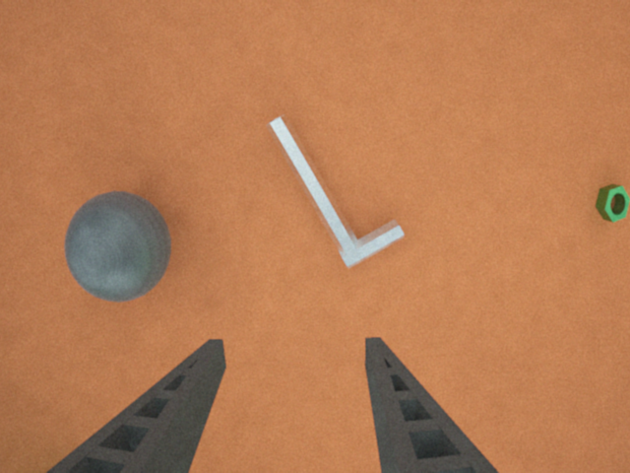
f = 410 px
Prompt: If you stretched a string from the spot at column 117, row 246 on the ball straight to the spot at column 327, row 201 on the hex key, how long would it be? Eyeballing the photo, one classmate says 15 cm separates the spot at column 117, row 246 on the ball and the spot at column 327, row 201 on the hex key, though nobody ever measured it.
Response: about 7.9 cm

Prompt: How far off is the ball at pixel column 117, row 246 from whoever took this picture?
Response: about 12.5 cm

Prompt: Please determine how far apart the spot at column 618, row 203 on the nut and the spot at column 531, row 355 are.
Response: about 8.9 cm

